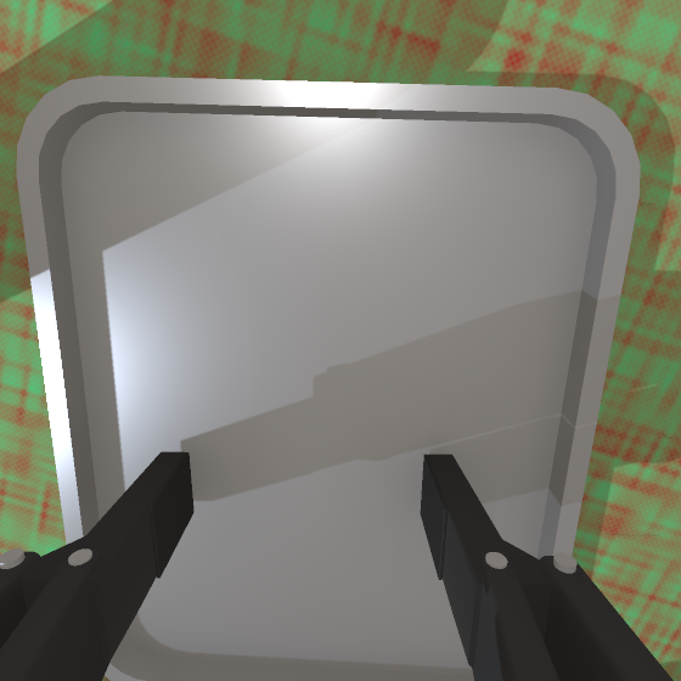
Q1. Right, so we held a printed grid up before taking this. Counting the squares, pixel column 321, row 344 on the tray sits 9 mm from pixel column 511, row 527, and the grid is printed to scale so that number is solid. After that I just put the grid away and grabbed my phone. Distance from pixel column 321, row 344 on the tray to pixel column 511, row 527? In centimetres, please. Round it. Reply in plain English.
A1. About 9 centimeters, going by the photo. Is 9 mm a typo?

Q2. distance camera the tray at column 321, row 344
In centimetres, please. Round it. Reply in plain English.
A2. 14 centimeters.

